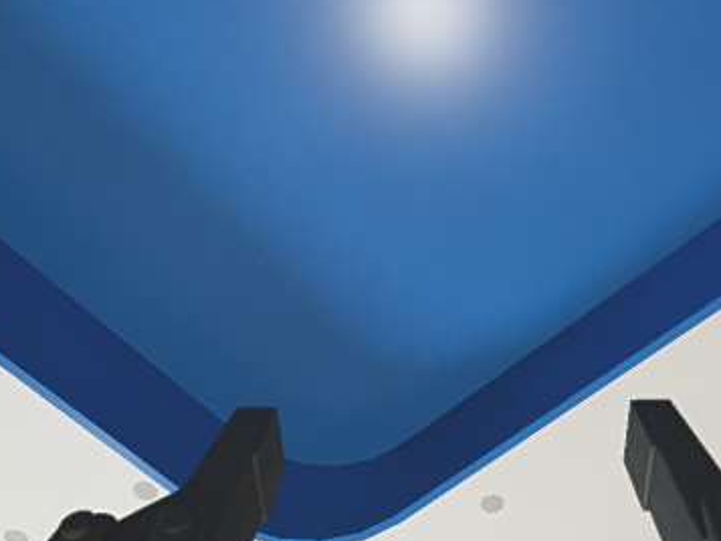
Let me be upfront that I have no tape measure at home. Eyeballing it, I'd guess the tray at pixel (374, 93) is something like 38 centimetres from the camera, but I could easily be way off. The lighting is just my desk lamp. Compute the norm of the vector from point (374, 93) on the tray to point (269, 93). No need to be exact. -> It's about 3 centimetres.
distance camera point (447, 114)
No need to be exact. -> 18 centimetres.
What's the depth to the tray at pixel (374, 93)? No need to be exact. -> I'd say 18 centimetres.
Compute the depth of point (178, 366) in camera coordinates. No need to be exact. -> Close to 23 centimetres.
